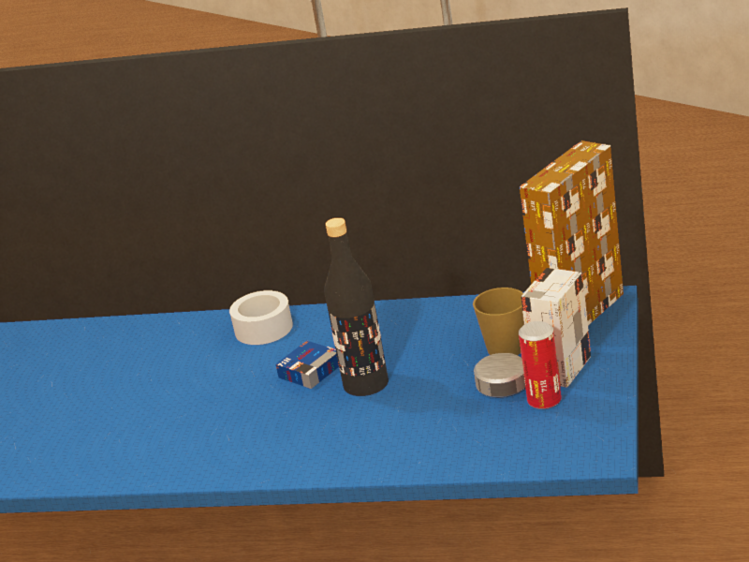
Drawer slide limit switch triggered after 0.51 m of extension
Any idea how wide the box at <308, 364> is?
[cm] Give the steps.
Depth: about 252.4 cm
Endpoints: (287, 381), (330, 347)
Apparent size = sqrt((330 - 287)^2 + (381 - 347)^2) = 55 px
Focal length: about 1500 px
True size = depth * apparent size / focal length = 252.4 * 55 / 1500 = 9.3 cm
